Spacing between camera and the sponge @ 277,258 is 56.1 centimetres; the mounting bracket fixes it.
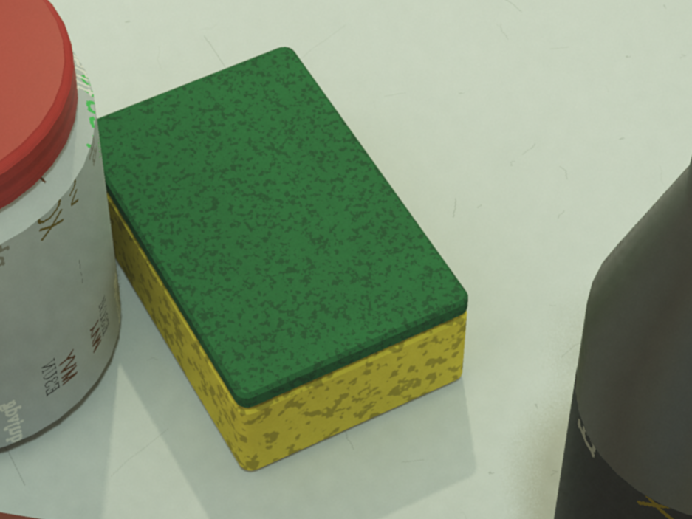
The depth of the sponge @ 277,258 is 56.1 centimetres.
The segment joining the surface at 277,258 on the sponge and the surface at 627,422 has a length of 16.6 centimetres.
